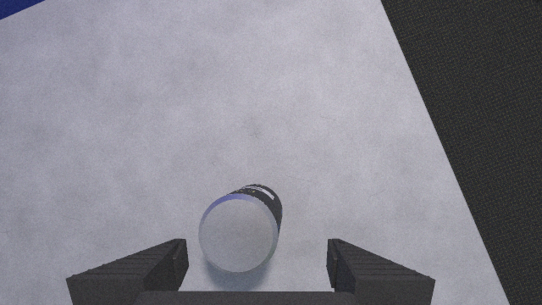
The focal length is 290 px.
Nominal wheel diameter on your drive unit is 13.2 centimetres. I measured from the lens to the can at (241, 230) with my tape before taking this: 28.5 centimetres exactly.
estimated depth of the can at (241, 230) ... 28.5 centimetres
